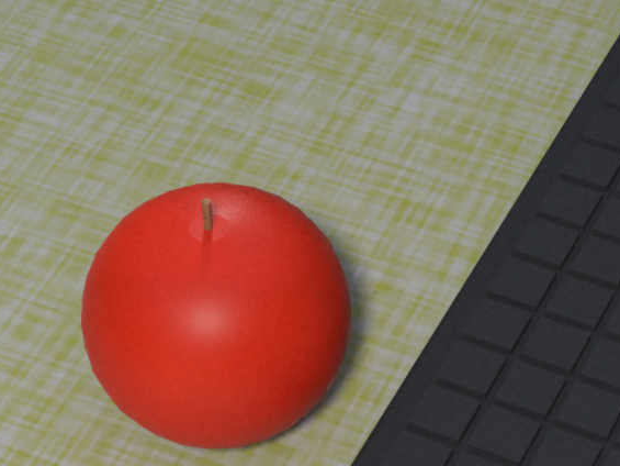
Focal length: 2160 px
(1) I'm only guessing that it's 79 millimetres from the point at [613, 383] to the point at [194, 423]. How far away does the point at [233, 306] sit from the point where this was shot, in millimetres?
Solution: 588 millimetres
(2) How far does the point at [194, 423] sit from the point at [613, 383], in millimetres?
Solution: 123 millimetres
